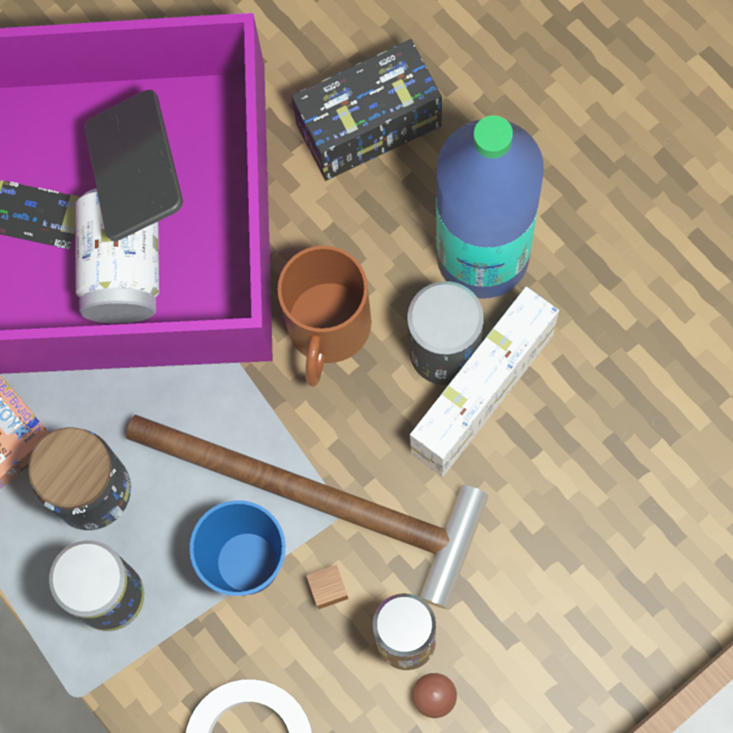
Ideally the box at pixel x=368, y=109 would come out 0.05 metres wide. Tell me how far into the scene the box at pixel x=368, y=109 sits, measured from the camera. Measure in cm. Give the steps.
True size ≈ 9.2 cm
Opposite edges: (348, 67), (388, 151)
Size in pixels = √((388 − 348)² + (151 − 67)²) = 93 px
Focal length ≈ 1890 px
Depth = focal length × true size ÷ size in pixels = 1890 × 9.2 ÷ 93 = 187.0 cm
